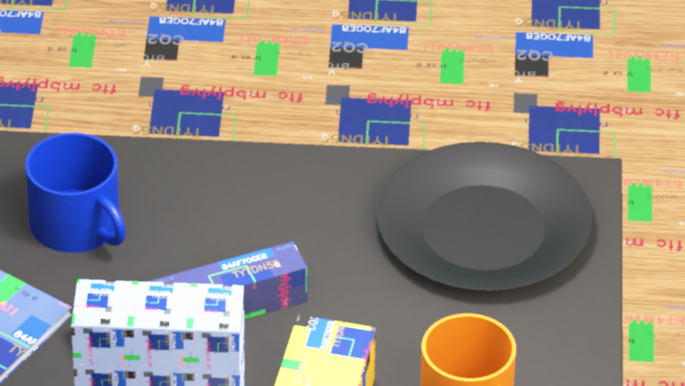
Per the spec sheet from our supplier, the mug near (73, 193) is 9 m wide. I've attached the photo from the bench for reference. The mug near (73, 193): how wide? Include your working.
9 m can't be right, so I'll go by the picture.
Distance ≈ 345.7 cm
Opposite edges: (28, 197), (117, 187)
Size in the image = √((117 − 28)² + (197 − 187)²) = 90 px
Focal length ≈ 3580 px
Physical size = distance × size in the image / focal length = 345.7 × 90 / 3580 = 8.7 cm
